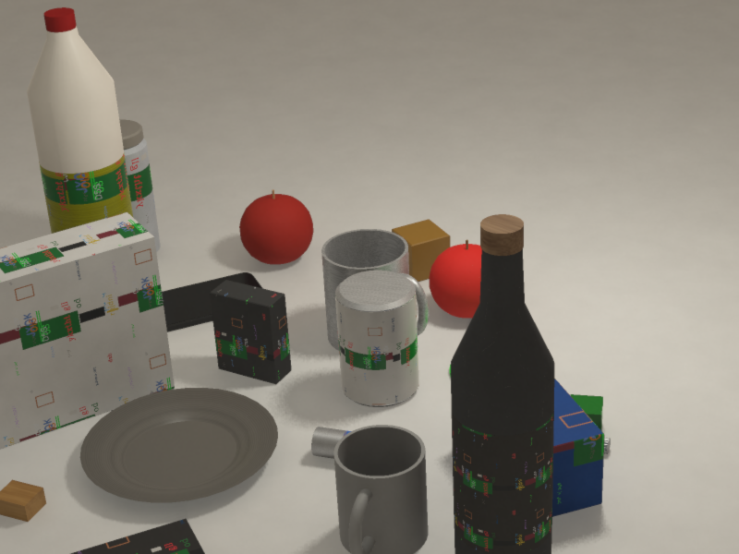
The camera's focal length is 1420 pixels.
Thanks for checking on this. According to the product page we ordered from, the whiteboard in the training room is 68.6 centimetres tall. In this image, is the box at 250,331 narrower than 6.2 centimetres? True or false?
False.
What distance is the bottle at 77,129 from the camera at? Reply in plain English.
About 142.9 centimetres.
